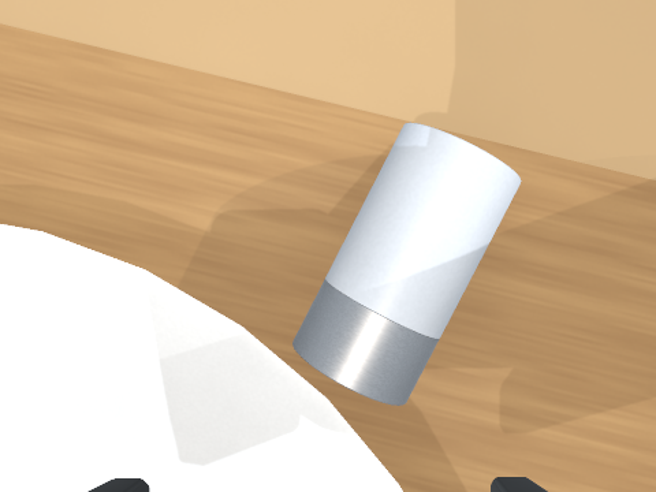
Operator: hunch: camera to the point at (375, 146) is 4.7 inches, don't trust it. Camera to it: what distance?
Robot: about 5.3 inches
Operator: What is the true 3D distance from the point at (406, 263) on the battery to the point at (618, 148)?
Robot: about 2.4 inches
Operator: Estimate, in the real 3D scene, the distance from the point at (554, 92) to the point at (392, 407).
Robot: about 3.1 inches
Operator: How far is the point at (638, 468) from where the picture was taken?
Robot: about 5.2 inches
